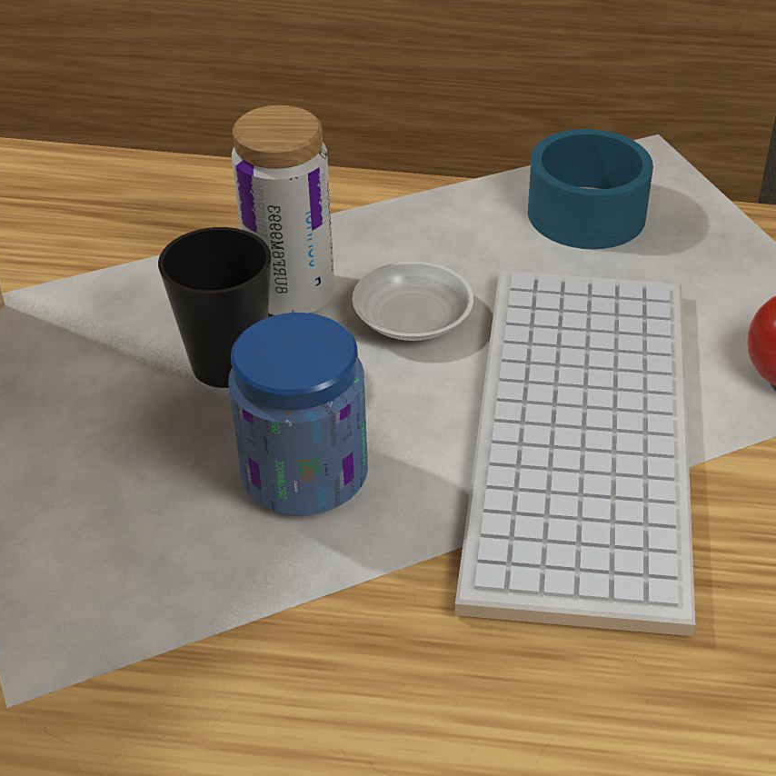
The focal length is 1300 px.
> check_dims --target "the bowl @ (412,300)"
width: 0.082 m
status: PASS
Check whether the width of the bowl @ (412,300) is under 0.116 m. Yes.
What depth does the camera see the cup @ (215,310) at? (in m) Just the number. 0.785
